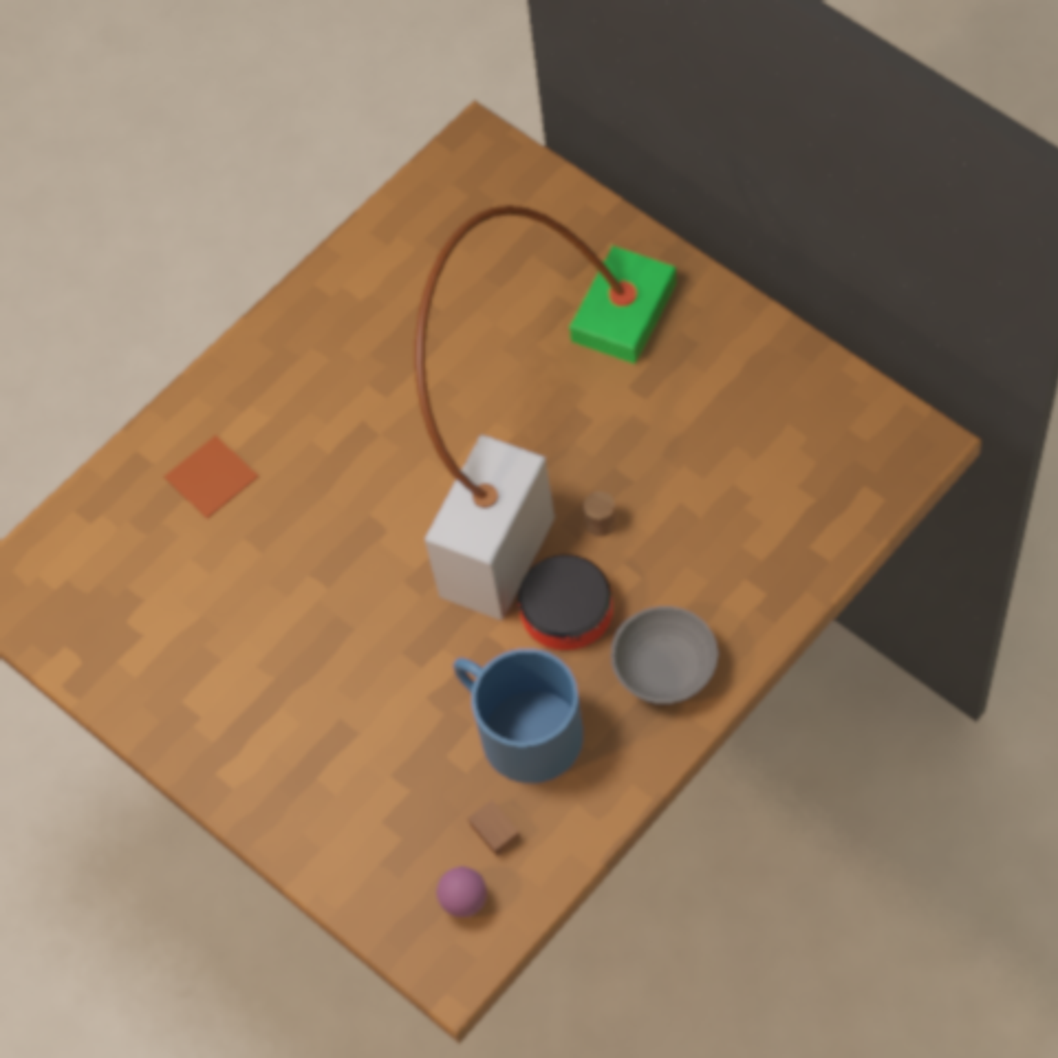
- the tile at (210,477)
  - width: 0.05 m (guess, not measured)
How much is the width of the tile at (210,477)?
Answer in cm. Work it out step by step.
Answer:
Distance from the camera ≈ 225.2 cm
Opposite edges: (186, 497), (237, 455)
Size in the image = √((237 - 186)² + (497 - 455)²) = 66 px
Focal length ≈ 2380 px
True size = distance from the camera × size in the image / focal length = 225.2 × 66 / 2380 = 6.2 cm
